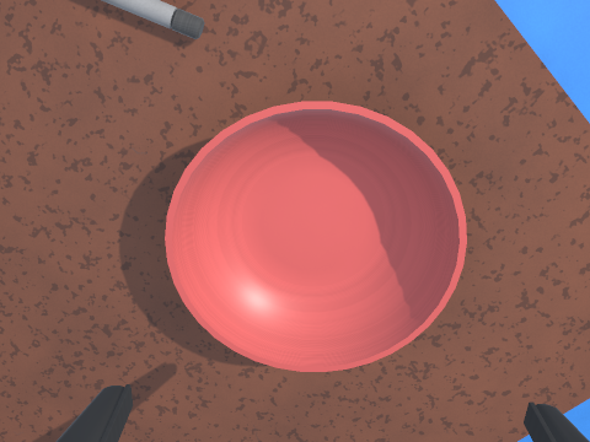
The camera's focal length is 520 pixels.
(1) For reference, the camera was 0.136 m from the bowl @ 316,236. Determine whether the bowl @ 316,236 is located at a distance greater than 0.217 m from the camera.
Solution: no
